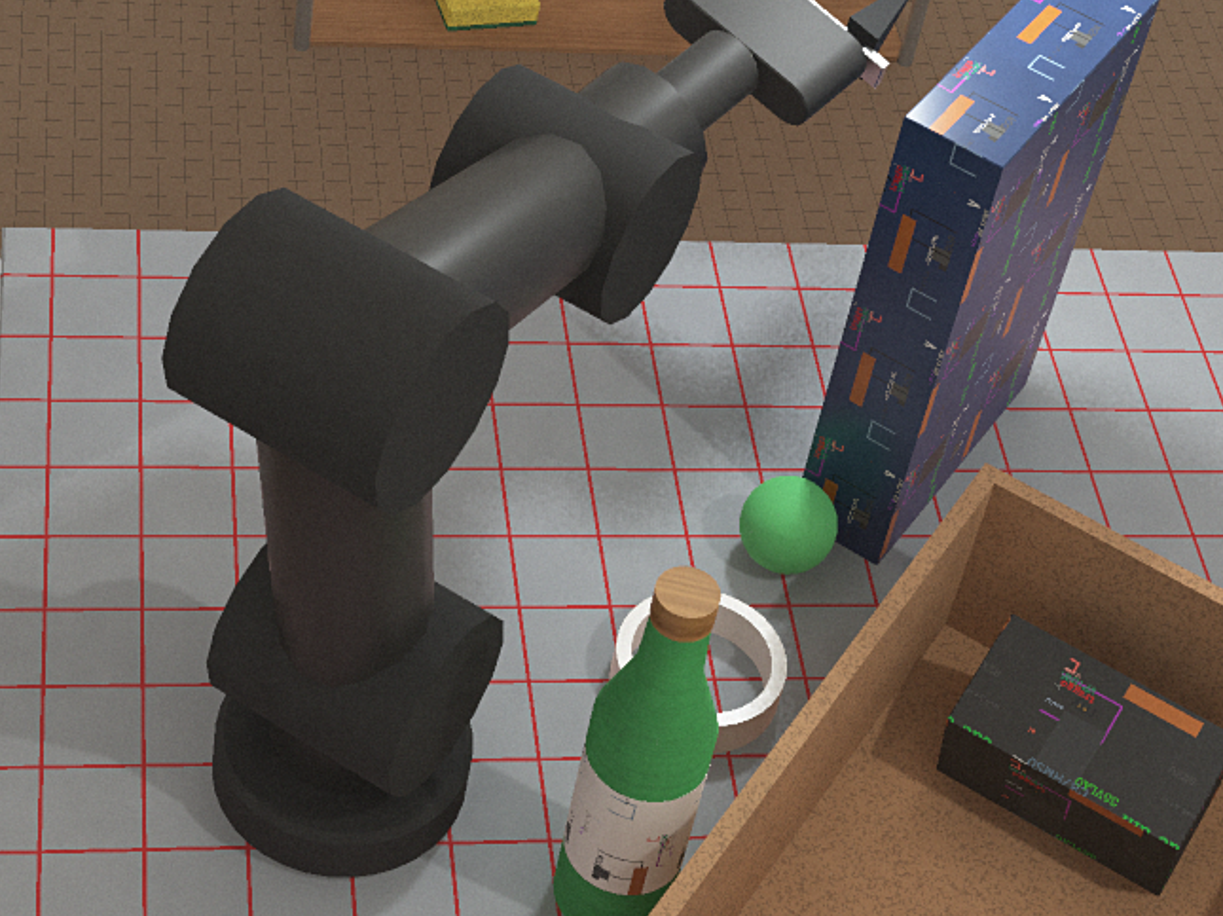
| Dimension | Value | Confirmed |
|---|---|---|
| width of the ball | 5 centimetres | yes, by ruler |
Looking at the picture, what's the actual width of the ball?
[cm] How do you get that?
Real span ≈ 5.0 cm (given)
No estimate is needed, so the answer is 5.0 cm.
